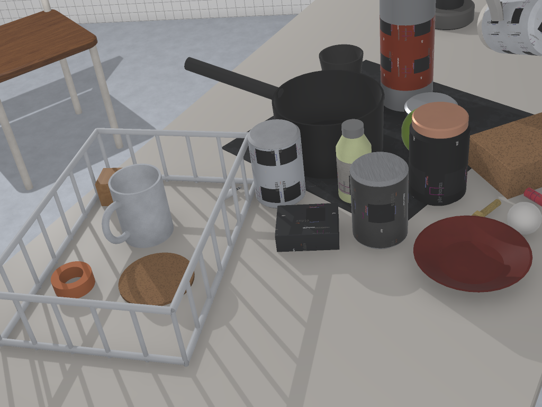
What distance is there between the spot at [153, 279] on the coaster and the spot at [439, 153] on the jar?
About 411 millimeters.

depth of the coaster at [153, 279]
About 959 millimeters.

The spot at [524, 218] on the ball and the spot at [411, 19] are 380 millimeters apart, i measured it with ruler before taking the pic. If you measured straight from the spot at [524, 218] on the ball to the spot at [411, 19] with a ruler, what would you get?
380 millimeters.

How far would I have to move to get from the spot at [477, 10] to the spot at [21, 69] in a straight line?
About 1599 millimeters.

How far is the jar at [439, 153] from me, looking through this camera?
About 969 millimeters.

